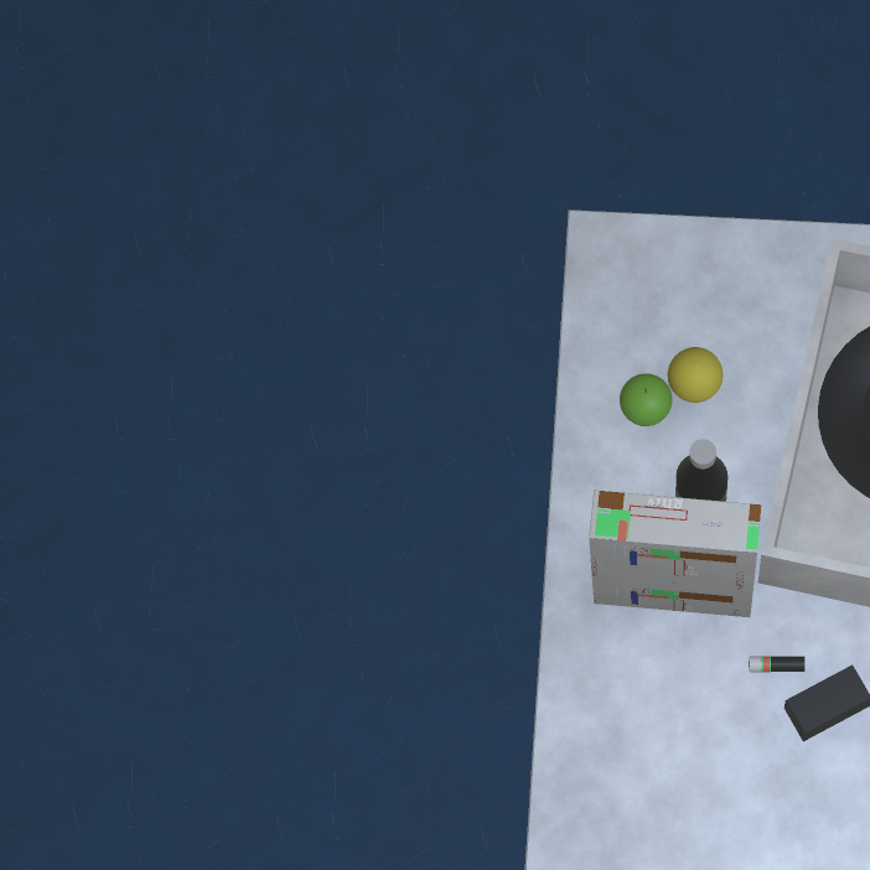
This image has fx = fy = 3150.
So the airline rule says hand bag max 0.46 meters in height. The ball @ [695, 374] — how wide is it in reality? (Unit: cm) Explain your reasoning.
Depth ≈ 375.0 cm
Opposite edges: (668, 374), (721, 374)
Span in the image = 721 − 668 = 53 px
True span = depth × span in the image / focal length = 375.0 × 53 / 3150 = 6.3 cm
